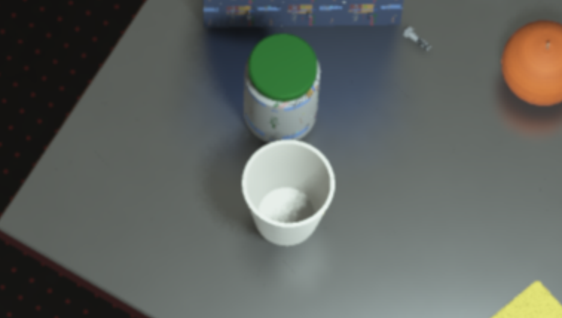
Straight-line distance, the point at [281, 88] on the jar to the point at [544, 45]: 0.8 ft.
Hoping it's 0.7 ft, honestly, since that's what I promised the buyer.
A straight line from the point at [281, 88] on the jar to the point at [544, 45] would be 0.8 ft long.
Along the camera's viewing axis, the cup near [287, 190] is 12 ft out.
